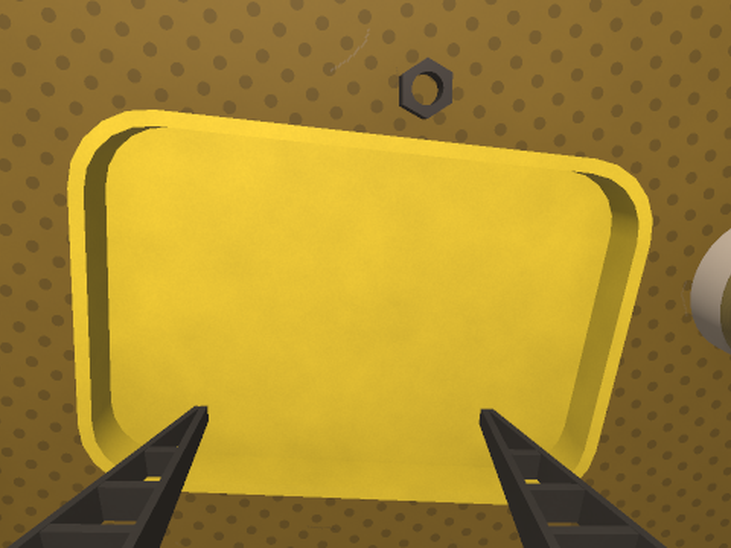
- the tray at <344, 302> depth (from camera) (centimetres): 18
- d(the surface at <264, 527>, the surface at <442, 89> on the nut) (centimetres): 18.5
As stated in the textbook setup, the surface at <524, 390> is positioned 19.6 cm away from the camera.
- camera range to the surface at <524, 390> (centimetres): 19.6
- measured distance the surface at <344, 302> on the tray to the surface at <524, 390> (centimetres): 8.1
